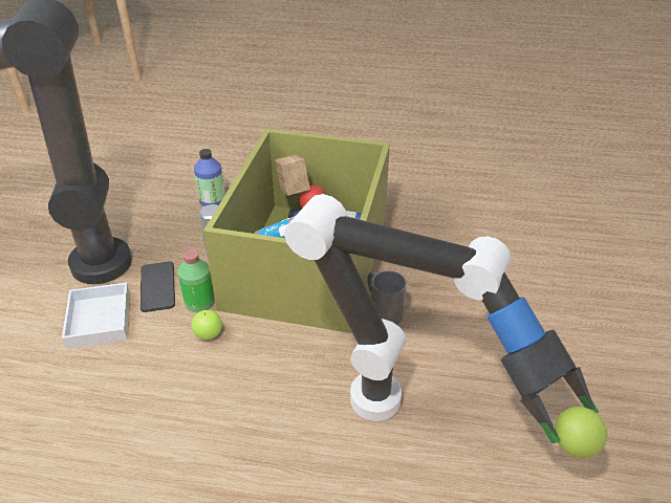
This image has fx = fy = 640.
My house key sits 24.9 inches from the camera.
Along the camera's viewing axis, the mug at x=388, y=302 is 51.1 inches out.
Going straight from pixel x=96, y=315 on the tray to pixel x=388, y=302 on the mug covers 24.3 inches.
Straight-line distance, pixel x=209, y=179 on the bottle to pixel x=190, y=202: 4.3 inches.
